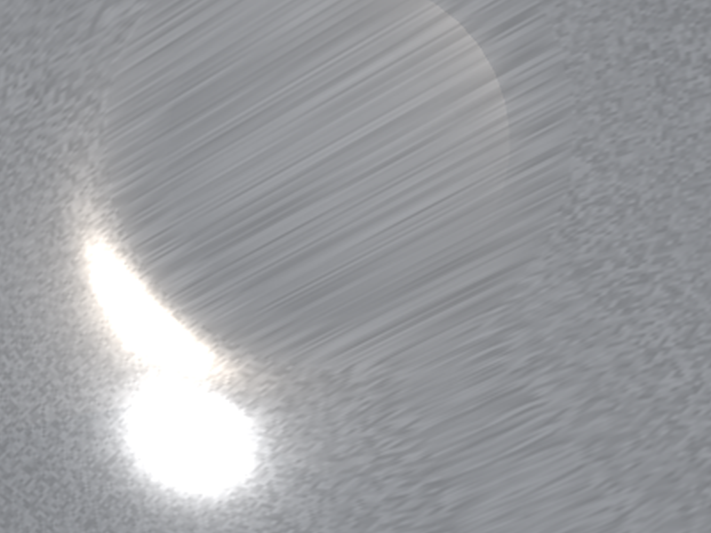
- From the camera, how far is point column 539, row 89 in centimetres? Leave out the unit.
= 11.1
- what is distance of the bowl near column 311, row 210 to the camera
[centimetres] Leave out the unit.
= 11.5
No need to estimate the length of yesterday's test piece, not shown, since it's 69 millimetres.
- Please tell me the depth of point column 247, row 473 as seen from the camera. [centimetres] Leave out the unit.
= 11.7
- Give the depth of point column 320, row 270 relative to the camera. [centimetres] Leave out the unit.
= 11.9
